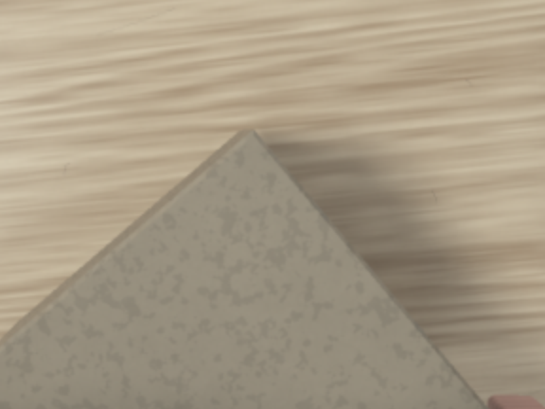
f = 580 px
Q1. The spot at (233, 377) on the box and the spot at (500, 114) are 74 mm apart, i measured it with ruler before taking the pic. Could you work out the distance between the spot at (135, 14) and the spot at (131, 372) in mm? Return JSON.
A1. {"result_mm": 67}

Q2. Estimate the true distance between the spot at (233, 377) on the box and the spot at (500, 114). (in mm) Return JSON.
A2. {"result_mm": 74}

